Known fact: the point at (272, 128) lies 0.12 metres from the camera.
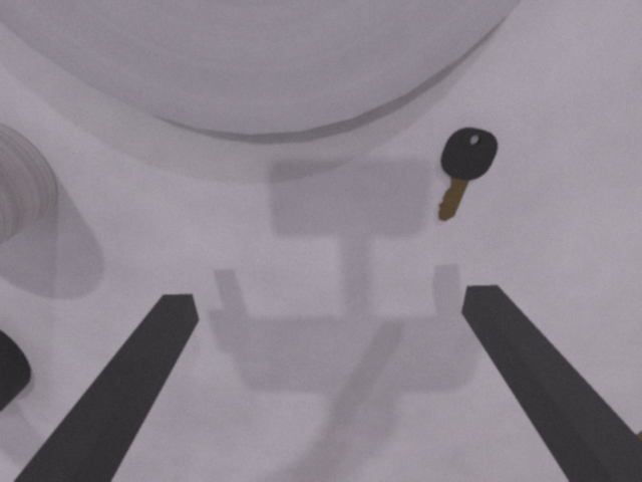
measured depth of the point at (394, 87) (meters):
0.112
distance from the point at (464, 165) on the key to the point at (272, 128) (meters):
0.089
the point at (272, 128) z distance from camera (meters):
0.12
